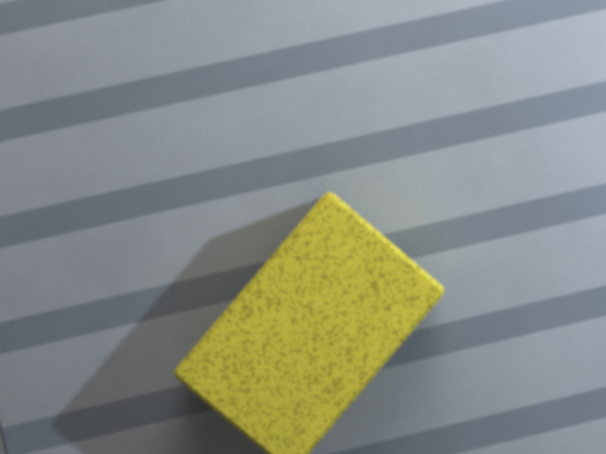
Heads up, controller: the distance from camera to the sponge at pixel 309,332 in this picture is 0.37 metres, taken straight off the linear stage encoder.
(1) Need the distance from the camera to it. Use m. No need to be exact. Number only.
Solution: 0.37
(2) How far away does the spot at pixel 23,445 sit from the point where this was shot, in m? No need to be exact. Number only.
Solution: 0.42
